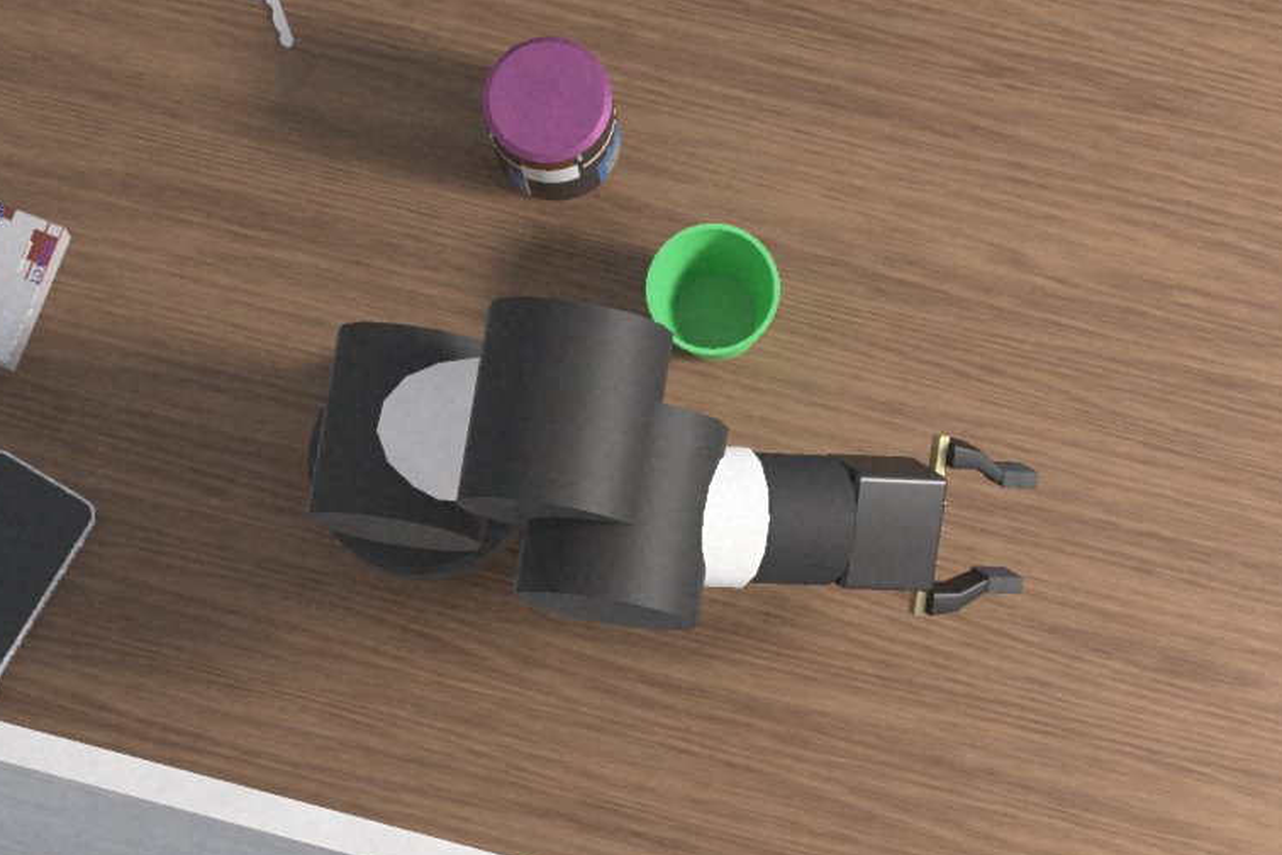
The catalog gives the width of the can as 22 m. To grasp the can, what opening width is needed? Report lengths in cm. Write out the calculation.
22 m can't be right, so I'll go by the picture.
Distance ~ 313.4 cm
Endpoints: (492, 137), (612, 100)
Size in pixels = sqrt((612 - 492)**2 + (137 - 100)**2) = 126 px
Focal length ~ 5510 px
Actual size = distance * size in pixels / focal length = 313.4 * 126 / 5510 = 7.2 cm
